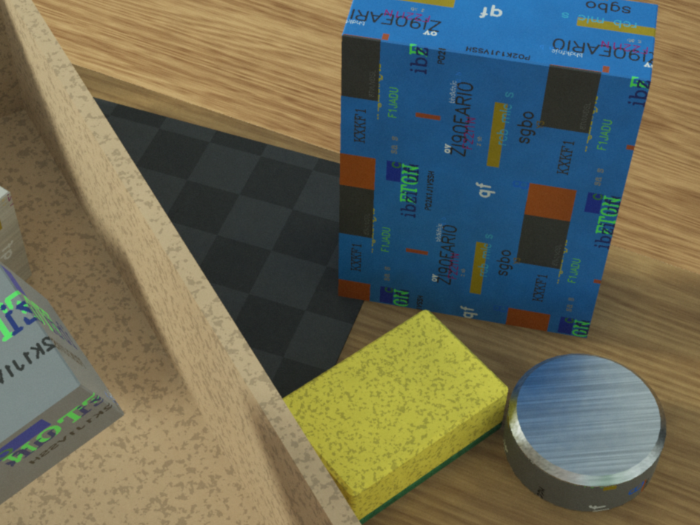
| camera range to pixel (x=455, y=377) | 74.1 cm. |
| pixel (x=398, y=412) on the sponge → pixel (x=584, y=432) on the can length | 9.9 cm. |
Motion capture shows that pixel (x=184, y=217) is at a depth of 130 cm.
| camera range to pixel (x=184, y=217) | 130 cm. |
